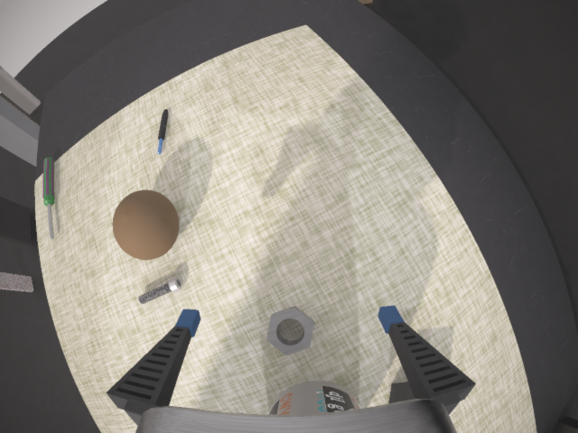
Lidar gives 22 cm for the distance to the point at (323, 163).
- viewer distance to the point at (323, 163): 22 cm
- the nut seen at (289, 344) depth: 17.2 cm
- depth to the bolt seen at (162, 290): 18.9 cm
